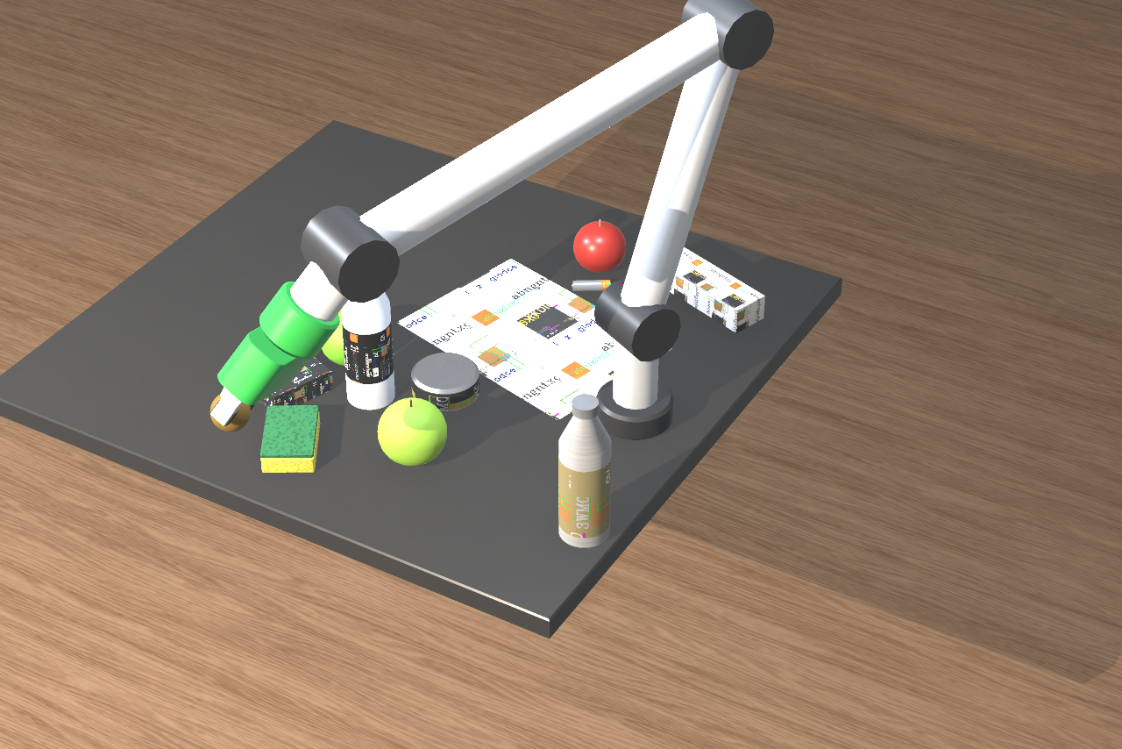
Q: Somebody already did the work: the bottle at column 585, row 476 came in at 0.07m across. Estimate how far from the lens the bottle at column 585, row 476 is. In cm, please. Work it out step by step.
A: Real size = 7.0 cm, as given
Edges: (558, 470), (610, 470)
Apparent size = 610 - 558 = 52 px
Focal length ~ 2250 px
Distance = focal length * real size / apparent size = 2250 * 7.0 / 52 = 302.9 cm
